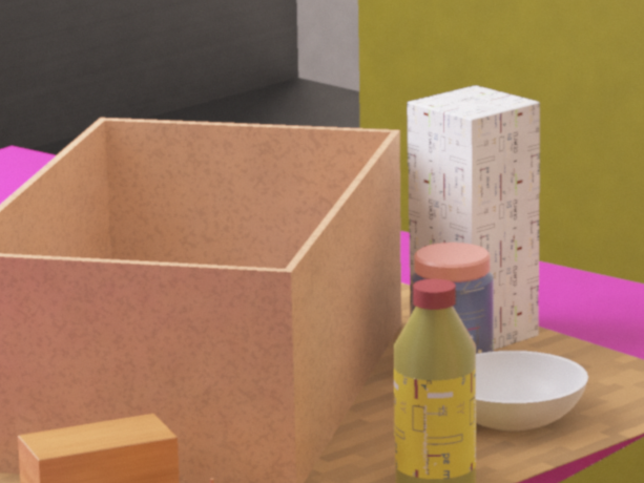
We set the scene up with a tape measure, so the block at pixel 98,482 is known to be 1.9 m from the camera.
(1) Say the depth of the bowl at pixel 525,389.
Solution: About 2.2 m
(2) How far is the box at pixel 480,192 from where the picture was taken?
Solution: About 2.2 m
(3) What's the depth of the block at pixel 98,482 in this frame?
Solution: 1.9 m
